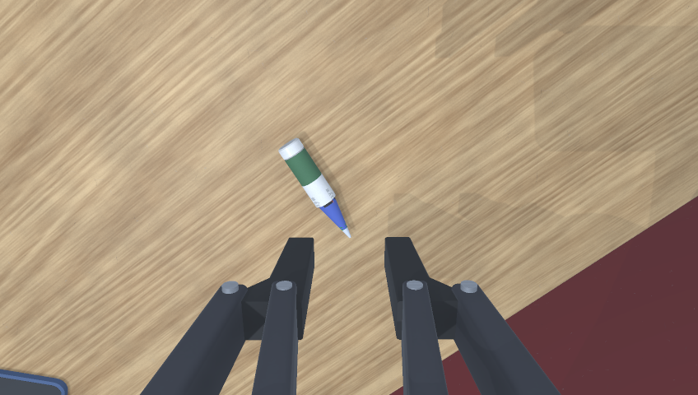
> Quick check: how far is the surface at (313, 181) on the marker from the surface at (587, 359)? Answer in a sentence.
Measured point to point, the surface at (313, 181) on the marker and the surface at (587, 359) are 26.7 cm apart.
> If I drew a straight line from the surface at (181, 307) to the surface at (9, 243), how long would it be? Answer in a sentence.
The vector from the surface at (181, 307) to the surface at (9, 243) has a length of 14.1 cm.
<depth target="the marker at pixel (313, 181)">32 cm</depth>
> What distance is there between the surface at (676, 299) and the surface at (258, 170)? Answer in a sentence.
Between the surface at (676, 299) and the surface at (258, 170), the distance is 33.5 cm.
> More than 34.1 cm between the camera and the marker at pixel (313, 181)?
No.
